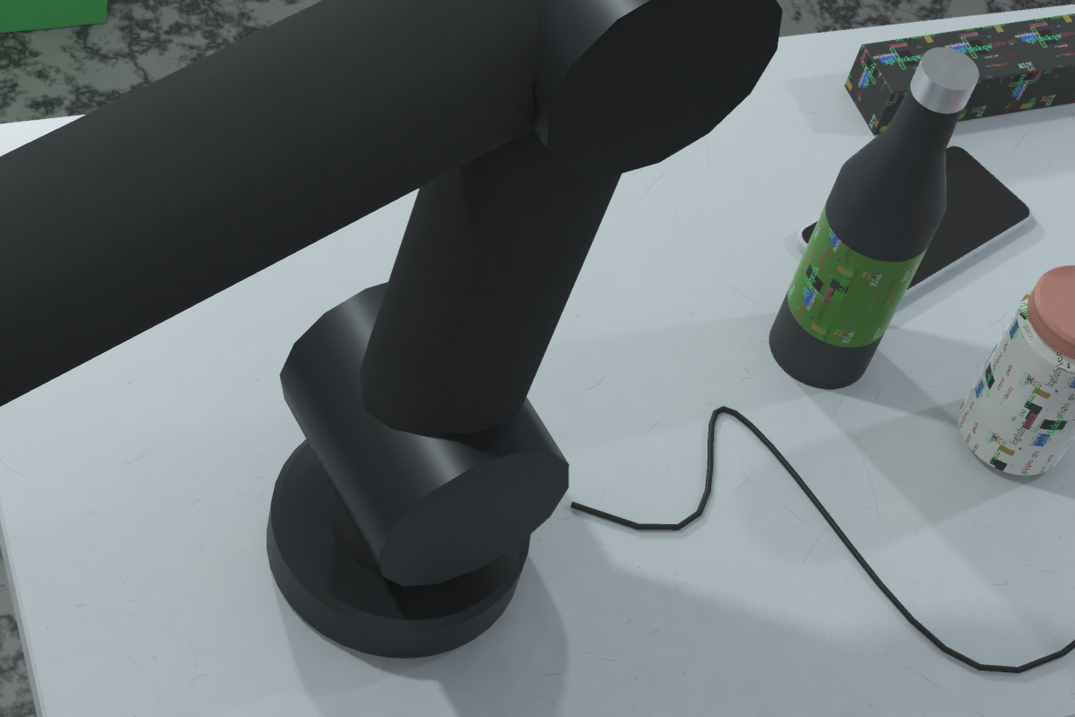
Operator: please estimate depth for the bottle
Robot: The camera is 115.3 centimeters from the bottle.
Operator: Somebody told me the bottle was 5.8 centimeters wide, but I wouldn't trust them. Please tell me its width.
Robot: Something like 5.9 centimeters.
